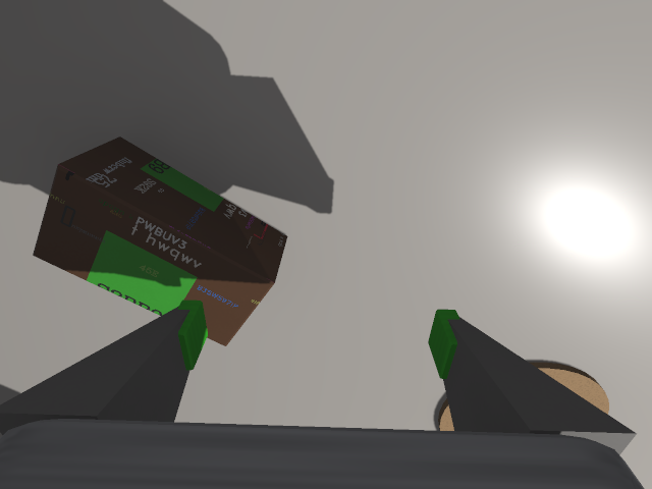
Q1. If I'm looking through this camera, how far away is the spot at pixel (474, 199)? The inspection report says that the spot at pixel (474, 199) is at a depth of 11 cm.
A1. 11 cm

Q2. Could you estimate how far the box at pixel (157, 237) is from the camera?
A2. 9 cm

